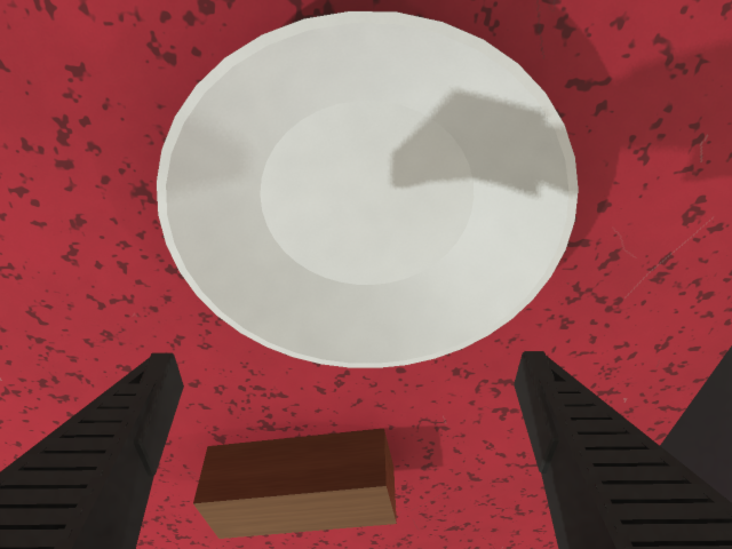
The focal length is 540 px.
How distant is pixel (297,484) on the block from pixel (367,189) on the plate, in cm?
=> 17
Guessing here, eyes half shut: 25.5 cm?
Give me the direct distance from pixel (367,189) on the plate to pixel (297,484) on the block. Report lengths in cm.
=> 17
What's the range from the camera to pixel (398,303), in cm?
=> 23
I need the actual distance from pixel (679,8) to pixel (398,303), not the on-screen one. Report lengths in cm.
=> 14.1
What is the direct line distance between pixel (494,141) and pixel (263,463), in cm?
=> 21.4
